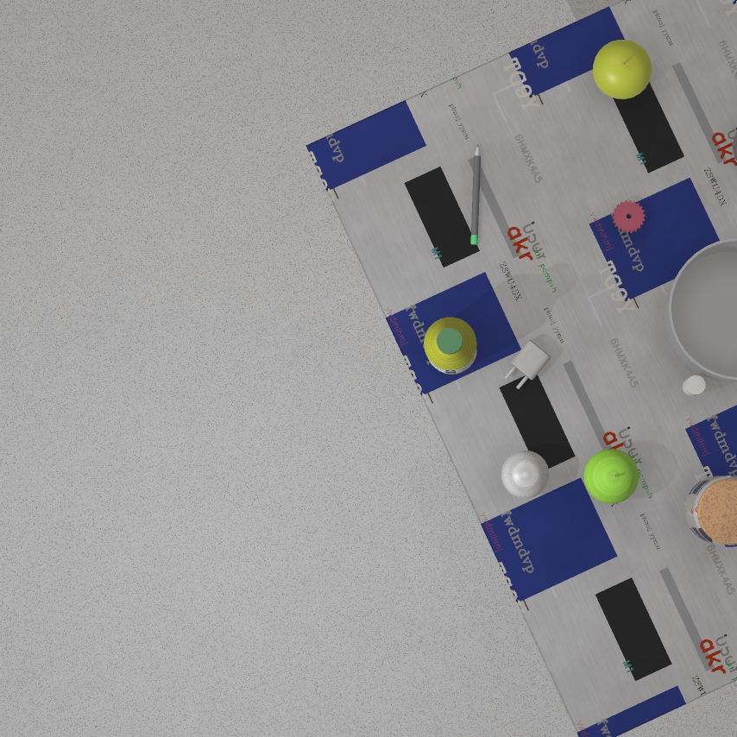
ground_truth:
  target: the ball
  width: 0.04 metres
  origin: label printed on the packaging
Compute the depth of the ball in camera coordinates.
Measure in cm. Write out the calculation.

Real size ≈ 4.0 cm (your figure)
Edges: (501, 474), (548, 474)
Size in pixels = 548 - 501 = 47 px
Focal length ≈ 1960 px
Distance = focal length × real size / size in pixels = 1960 × 4.0 / 47 = 166.8 cm
